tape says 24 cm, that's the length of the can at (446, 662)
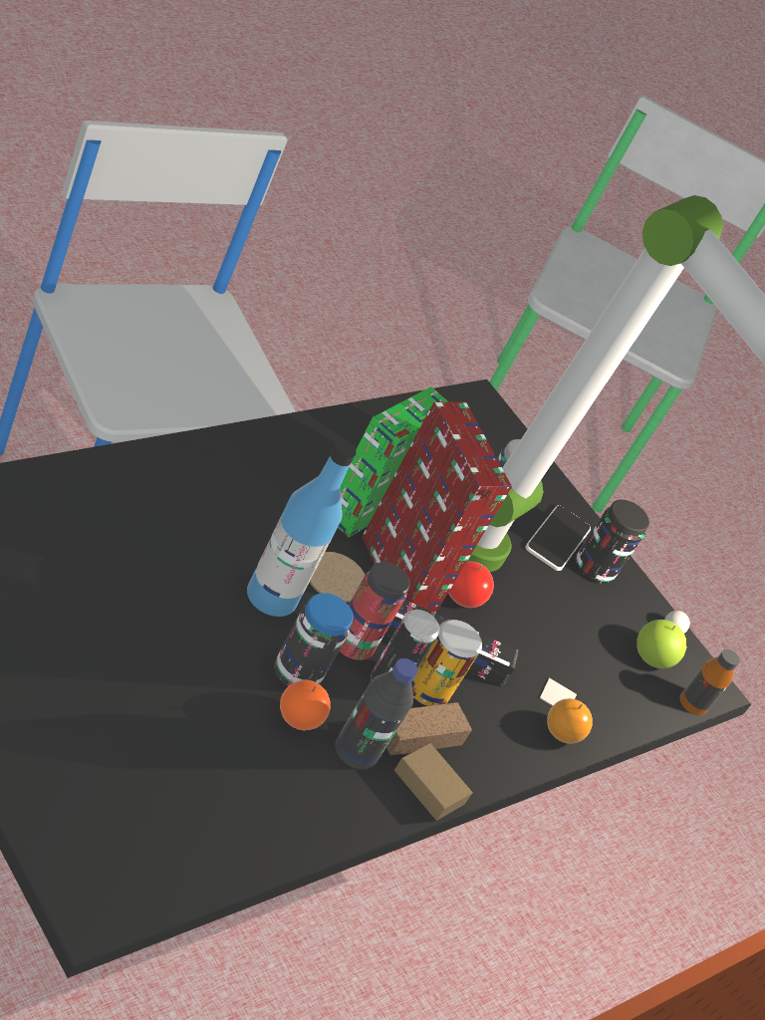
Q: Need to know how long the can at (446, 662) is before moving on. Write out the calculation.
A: Physical size ~ 24.0 cm (given)
There's nothing to calculate: the length is 24.0 cm.
